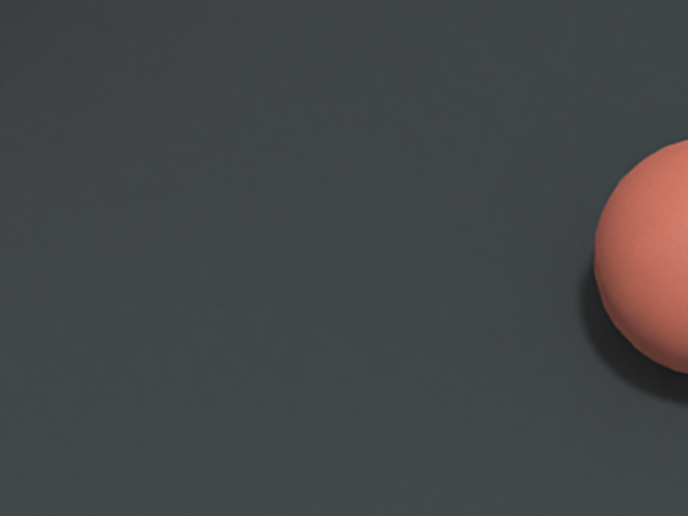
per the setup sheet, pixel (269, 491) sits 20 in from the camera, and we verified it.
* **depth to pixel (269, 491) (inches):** 20
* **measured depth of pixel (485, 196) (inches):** 21
